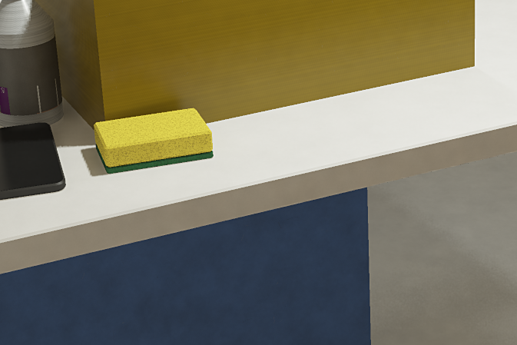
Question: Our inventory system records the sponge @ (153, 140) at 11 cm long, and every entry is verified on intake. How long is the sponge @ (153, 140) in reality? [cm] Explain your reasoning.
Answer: True size = 11.0 cm (your figure)
No estimate is needed, so the answer is 11.0 cm.
